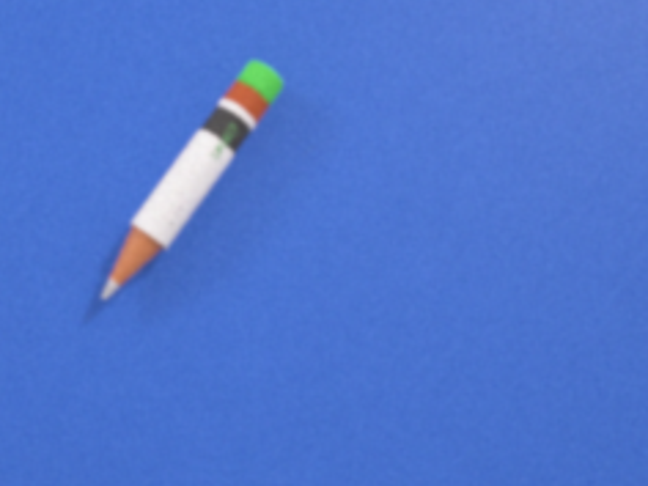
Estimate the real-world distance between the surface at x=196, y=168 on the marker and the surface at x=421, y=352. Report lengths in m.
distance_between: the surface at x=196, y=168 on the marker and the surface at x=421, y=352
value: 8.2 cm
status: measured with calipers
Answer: It comes to 0.082 m.
